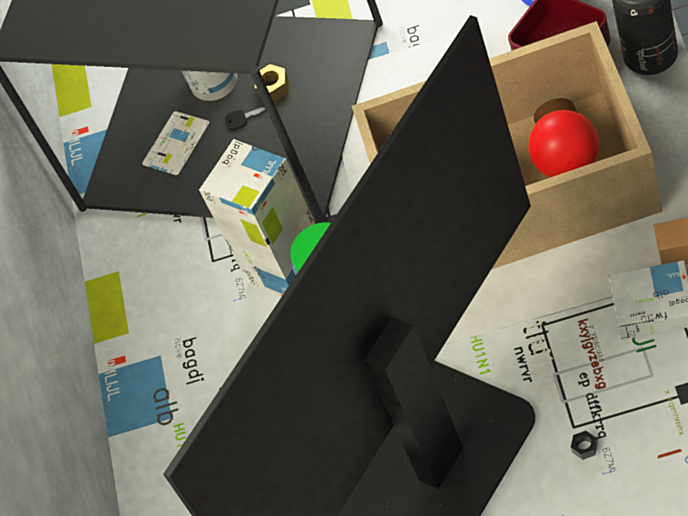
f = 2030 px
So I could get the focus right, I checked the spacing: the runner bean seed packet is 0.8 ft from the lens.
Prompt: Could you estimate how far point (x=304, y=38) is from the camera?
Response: Around 8.5 ft

